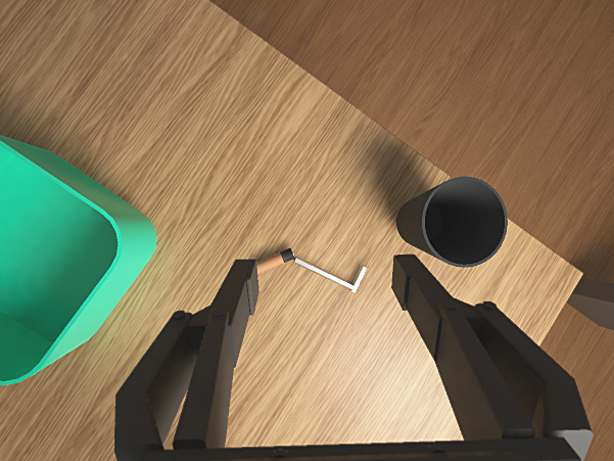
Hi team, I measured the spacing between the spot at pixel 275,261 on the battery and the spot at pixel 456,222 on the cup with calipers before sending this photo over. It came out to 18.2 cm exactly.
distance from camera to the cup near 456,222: 31.6 cm
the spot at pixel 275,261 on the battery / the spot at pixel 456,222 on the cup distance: 18.2 cm
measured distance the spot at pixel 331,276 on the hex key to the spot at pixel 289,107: 17.4 cm
